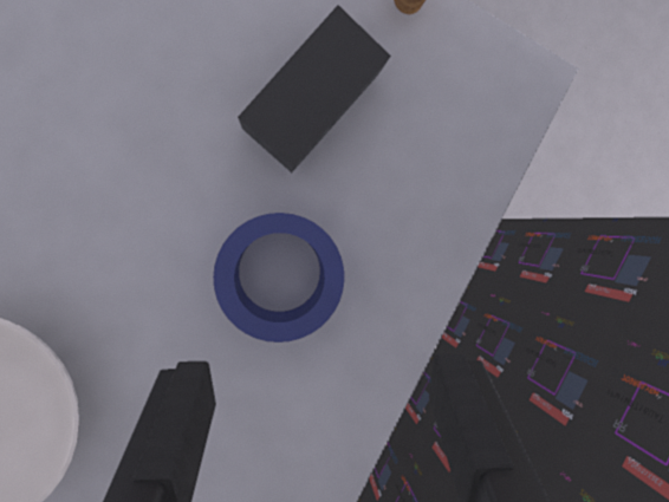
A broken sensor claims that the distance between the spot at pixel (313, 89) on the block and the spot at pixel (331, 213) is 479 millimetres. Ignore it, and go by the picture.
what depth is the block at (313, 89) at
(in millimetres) 368 millimetres.
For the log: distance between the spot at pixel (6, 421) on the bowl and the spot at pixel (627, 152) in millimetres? They're about 1717 millimetres apart.
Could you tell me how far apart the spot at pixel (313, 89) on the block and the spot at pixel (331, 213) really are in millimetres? I get 115 millimetres.
